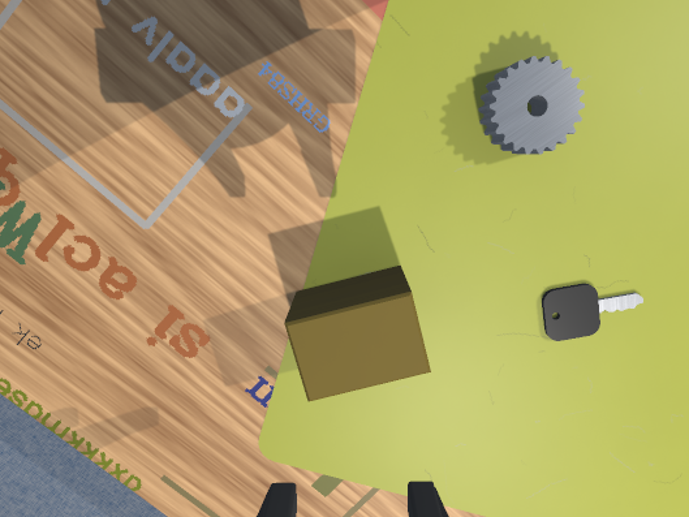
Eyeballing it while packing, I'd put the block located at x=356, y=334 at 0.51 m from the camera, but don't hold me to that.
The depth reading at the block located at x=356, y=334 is 0.2 m.
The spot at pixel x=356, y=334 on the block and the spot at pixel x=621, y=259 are 0.14 m apart.
